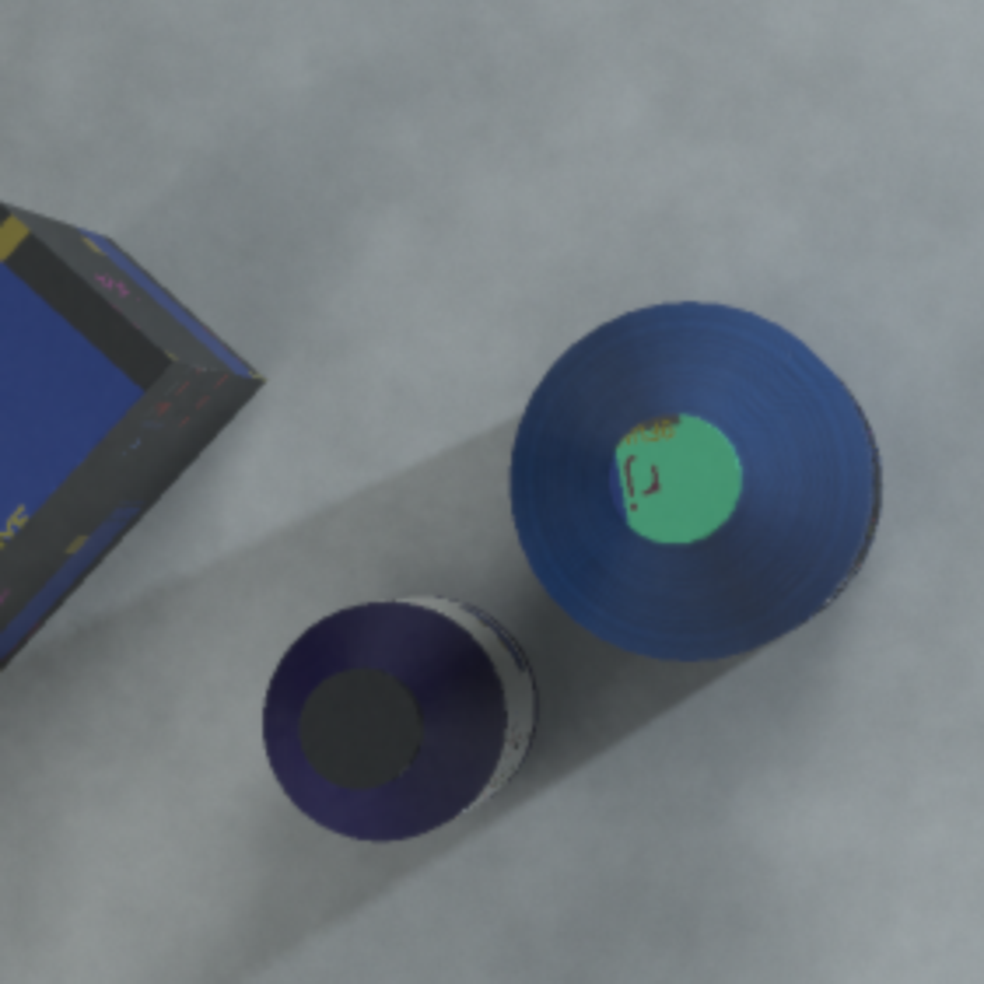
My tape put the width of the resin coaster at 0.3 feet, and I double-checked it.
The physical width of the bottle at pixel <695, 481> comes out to 0.3 feet.
